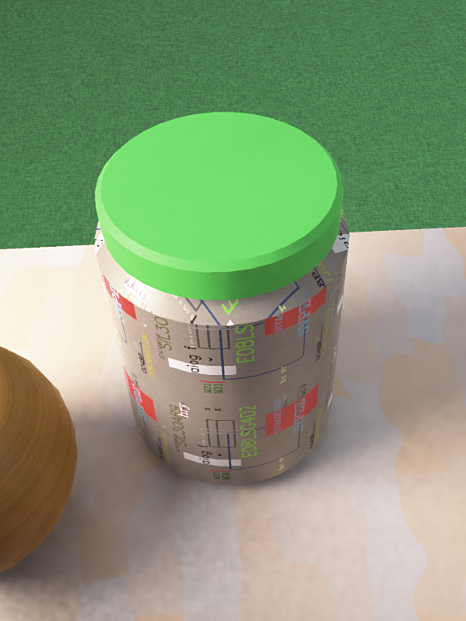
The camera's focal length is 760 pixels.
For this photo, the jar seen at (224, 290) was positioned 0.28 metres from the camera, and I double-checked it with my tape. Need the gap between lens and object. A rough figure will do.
0.28 metres.

